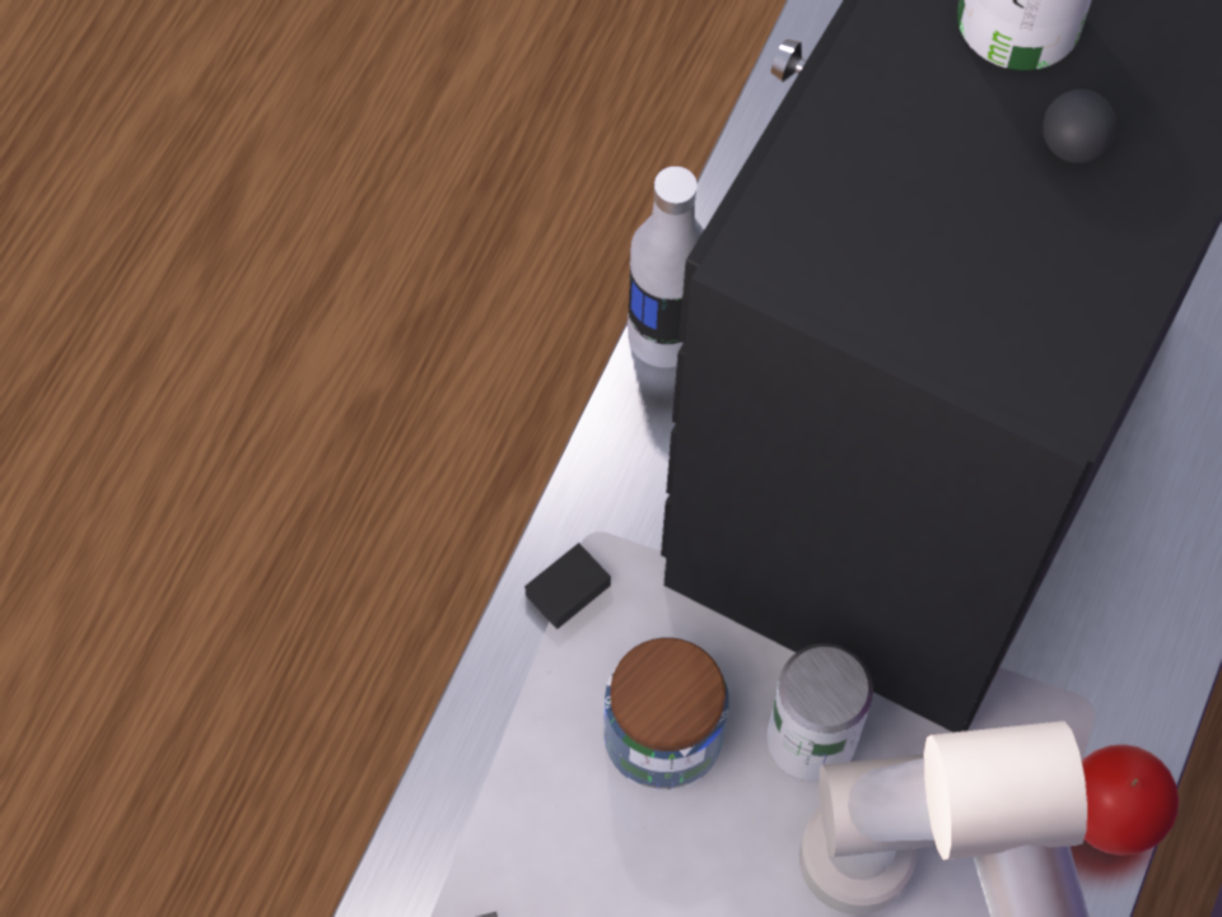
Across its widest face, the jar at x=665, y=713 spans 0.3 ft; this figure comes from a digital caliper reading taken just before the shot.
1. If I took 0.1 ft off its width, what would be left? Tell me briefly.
Going by the figure you gave, it's 0.2 ft.
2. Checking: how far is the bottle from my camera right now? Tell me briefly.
The scene depth at the bottle is 6.3 ft.
